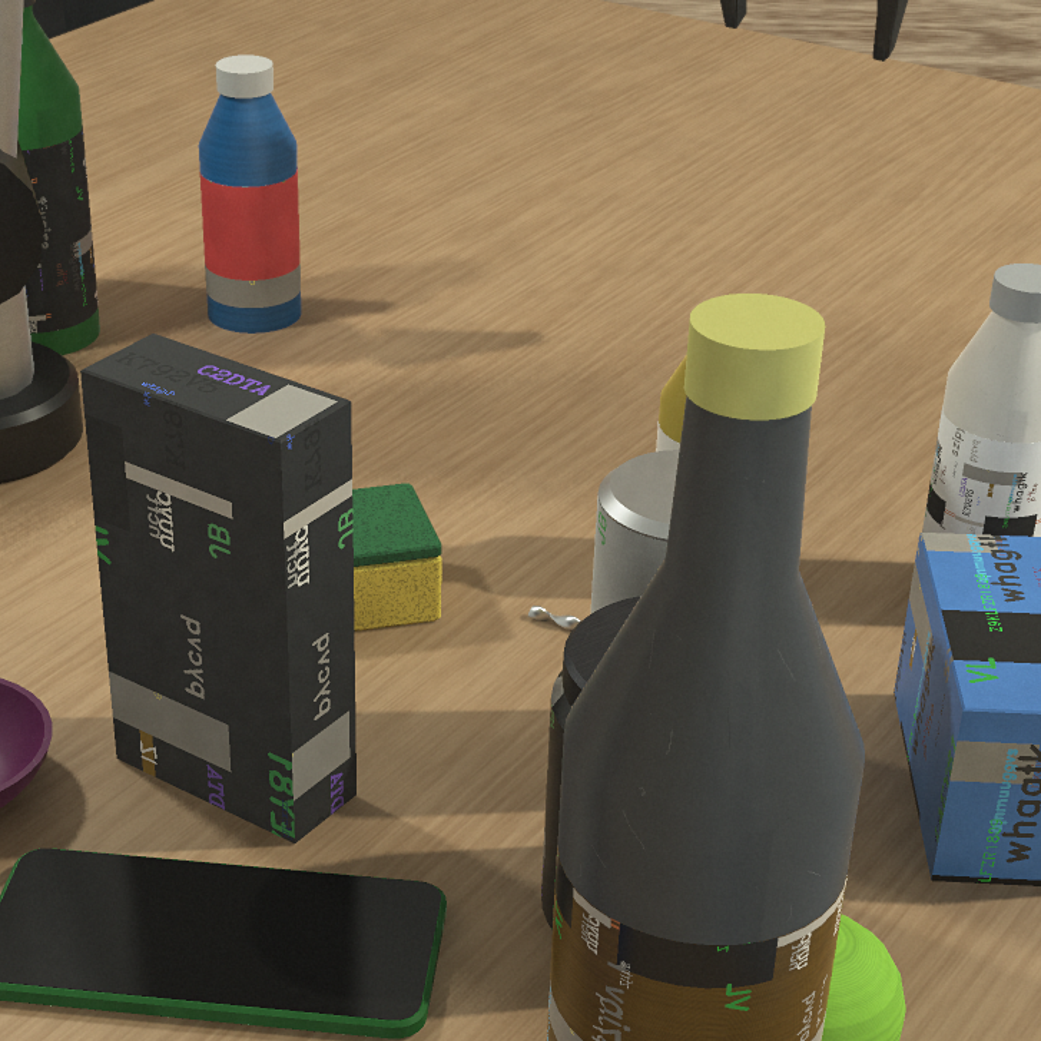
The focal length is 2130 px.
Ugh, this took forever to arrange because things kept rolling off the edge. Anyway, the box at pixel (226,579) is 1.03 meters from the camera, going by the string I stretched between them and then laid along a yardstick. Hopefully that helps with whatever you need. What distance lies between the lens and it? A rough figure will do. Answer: 1.03 meters
